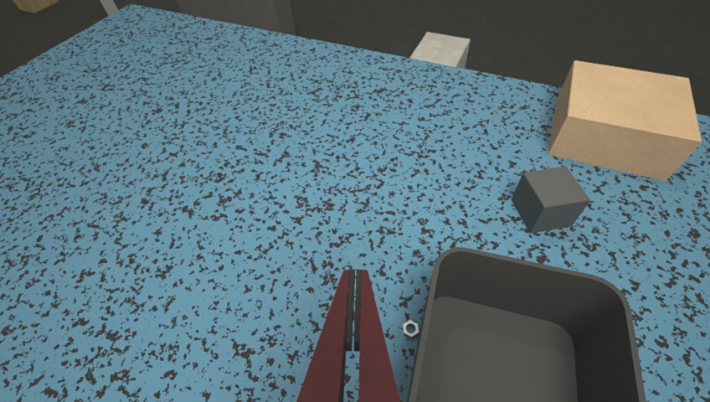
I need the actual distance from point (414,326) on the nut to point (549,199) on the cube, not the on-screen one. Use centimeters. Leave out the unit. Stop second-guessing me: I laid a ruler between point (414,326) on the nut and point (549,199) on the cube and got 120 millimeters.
12
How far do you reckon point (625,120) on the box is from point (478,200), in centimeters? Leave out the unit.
11.8
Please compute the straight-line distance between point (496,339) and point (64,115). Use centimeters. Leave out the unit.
44.7
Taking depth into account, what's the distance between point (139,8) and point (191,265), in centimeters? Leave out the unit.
46.2
